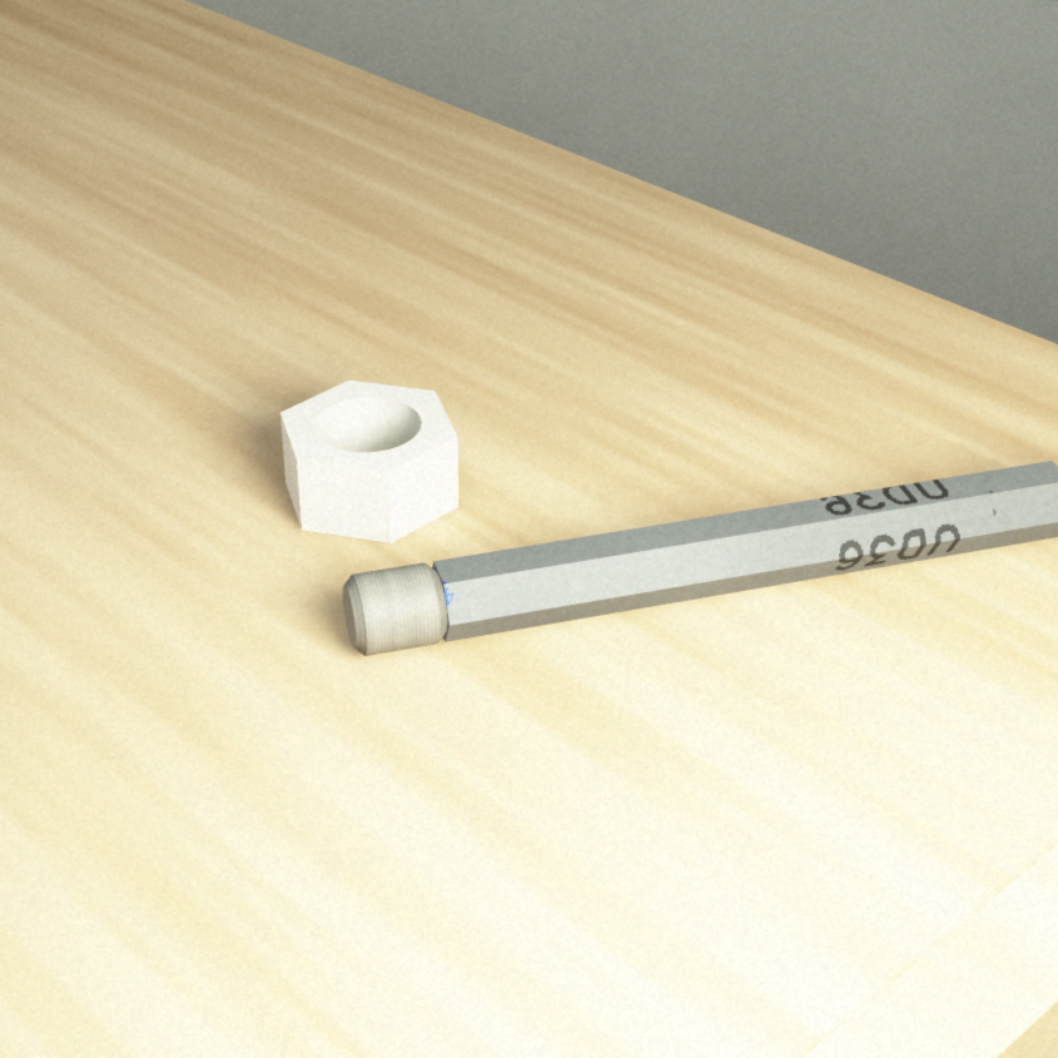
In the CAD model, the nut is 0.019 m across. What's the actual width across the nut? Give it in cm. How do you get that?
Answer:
Real size = 1.9 cm (your figure)
No estimate is needed, so the answer is 1.9 cm.
